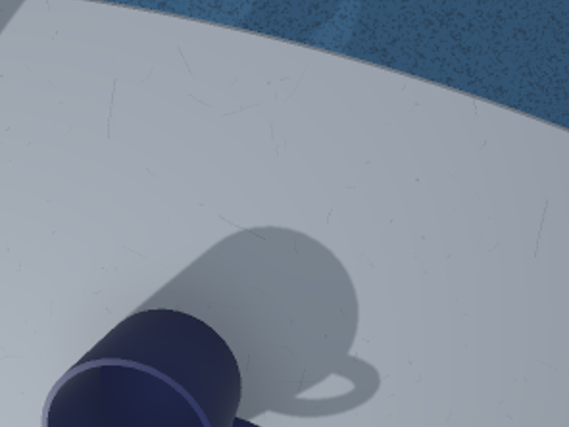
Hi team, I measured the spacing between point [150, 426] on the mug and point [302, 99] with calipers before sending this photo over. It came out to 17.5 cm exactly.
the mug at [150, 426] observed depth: 28.7 cm
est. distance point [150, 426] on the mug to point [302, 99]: 17.5 cm
